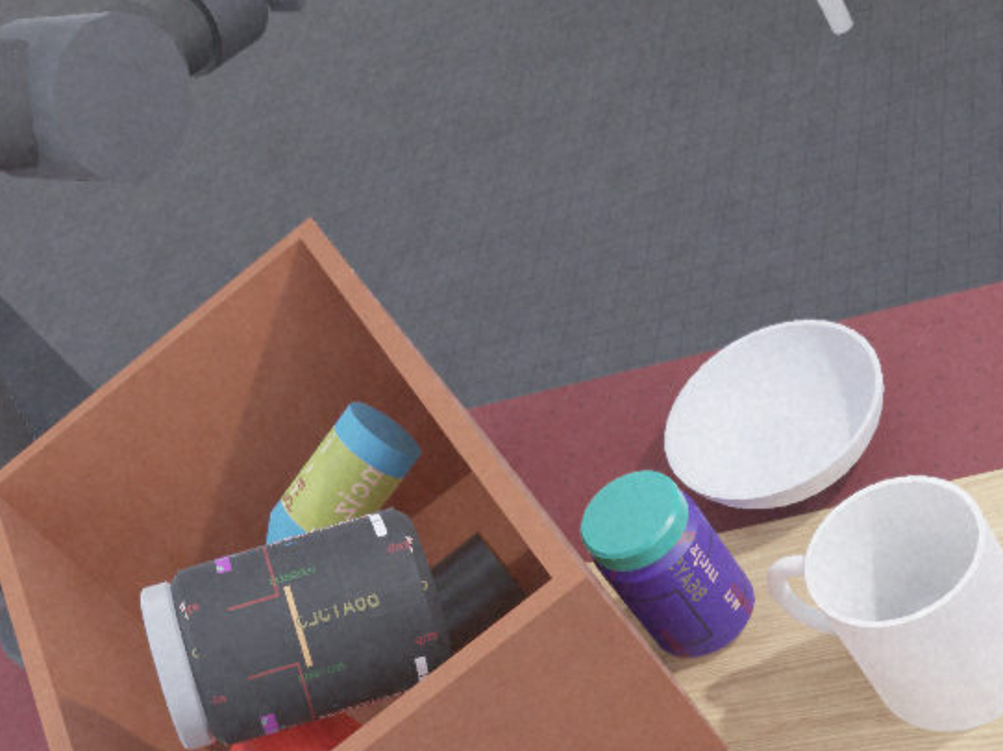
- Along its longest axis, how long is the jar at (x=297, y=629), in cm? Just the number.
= 13.2
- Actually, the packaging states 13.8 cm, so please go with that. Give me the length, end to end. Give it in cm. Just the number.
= 13.8
